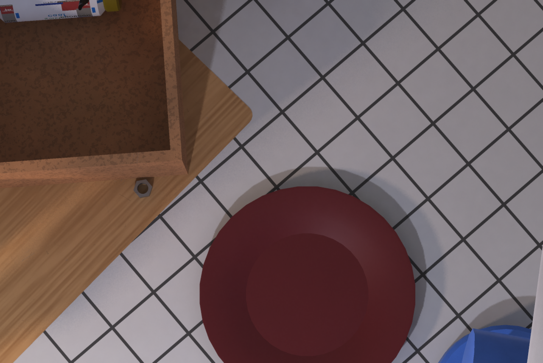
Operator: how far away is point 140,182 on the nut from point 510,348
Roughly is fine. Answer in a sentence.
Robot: Taking depth into account, point 140,182 on the nut and point 510,348 are 0.4m apart.
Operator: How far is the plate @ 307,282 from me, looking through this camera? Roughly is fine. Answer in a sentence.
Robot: The distance from the camera to the plate @ 307,282 is 1.8m.
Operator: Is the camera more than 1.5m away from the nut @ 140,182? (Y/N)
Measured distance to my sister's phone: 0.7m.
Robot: Y
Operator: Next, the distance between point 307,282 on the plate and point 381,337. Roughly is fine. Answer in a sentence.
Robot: Measured in 3D, the distance from point 307,282 on the plate to point 381,337 is 0.1m.
